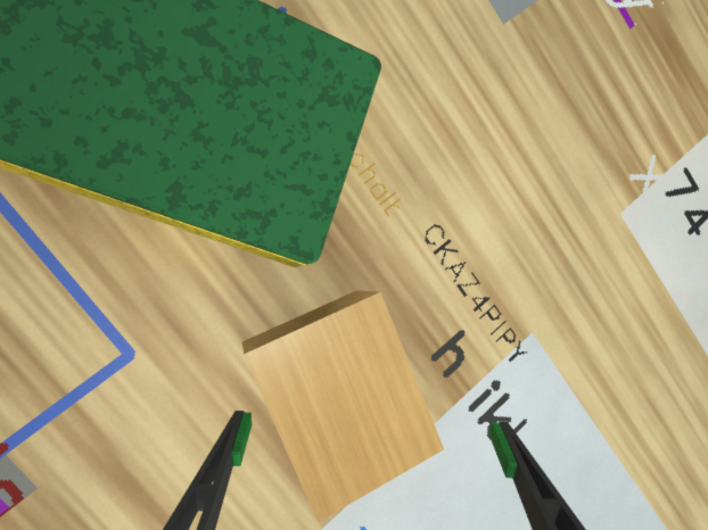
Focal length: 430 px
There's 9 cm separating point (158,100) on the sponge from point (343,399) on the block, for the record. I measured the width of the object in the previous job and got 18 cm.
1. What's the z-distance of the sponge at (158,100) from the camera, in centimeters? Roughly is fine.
10 cm
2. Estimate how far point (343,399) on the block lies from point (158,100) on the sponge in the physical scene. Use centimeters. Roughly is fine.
9 cm
